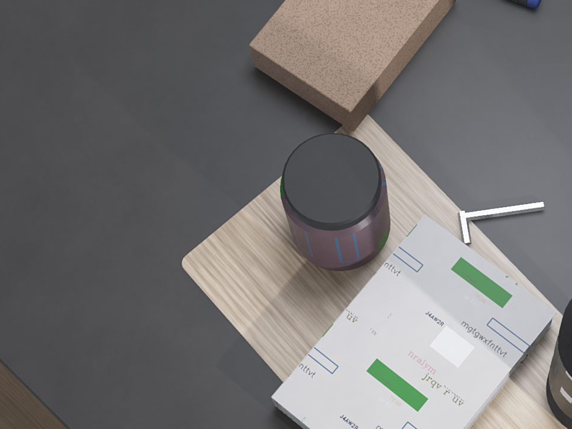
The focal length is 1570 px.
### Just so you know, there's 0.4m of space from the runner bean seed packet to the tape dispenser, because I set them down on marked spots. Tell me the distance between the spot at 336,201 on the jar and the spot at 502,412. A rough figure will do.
approx. 0.2m

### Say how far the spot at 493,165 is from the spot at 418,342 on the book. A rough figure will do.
approx. 0.2m

